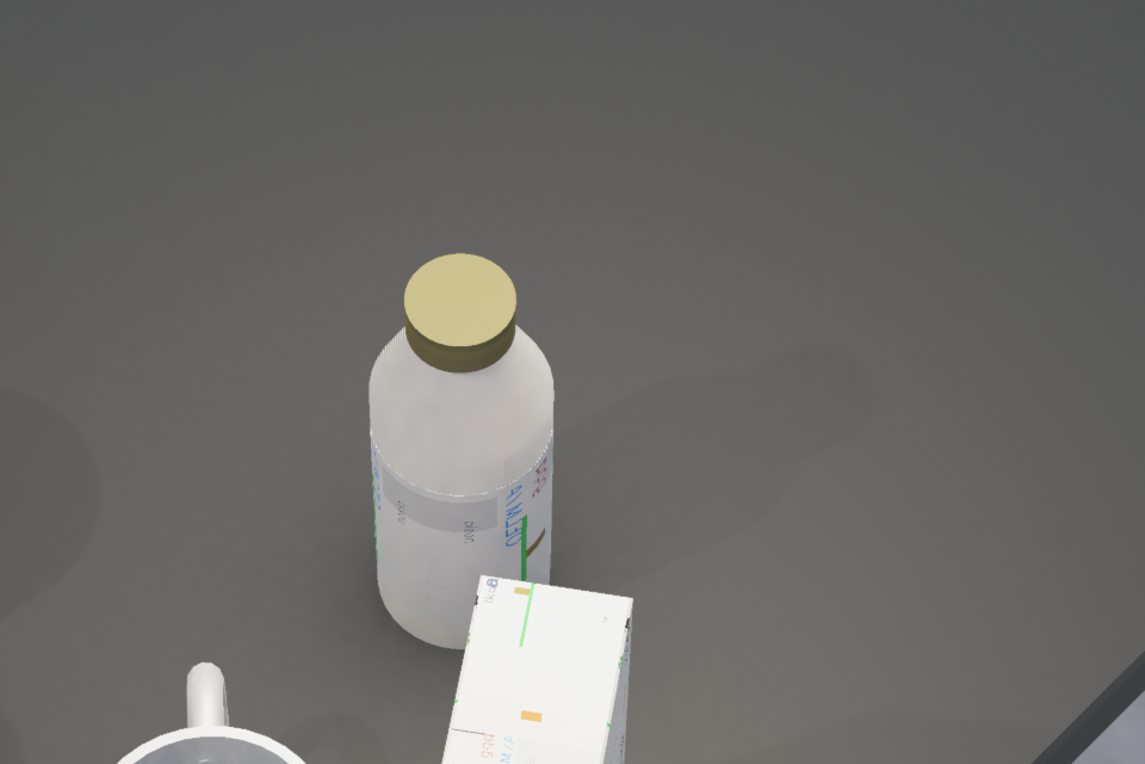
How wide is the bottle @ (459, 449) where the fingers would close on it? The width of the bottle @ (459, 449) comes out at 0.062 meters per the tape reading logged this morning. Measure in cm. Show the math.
True size = 6.2 cm (from the question)
No estimate is needed, so the answer is 6.2 cm.
